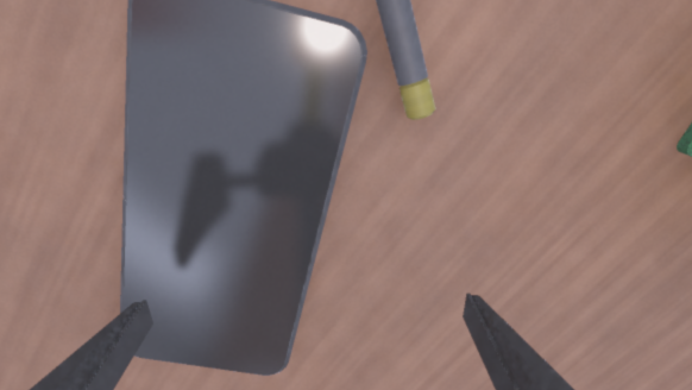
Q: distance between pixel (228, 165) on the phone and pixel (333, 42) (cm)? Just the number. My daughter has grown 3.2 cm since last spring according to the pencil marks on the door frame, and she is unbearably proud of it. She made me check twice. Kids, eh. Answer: 5
